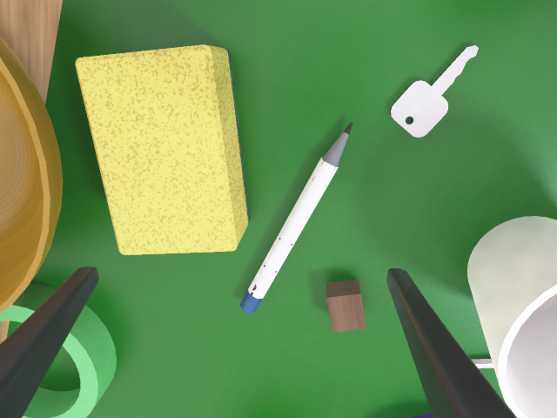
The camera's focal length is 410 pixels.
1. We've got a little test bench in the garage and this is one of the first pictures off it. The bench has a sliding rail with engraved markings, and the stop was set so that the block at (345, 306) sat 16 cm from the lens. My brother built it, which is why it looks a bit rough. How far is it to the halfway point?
8 cm.
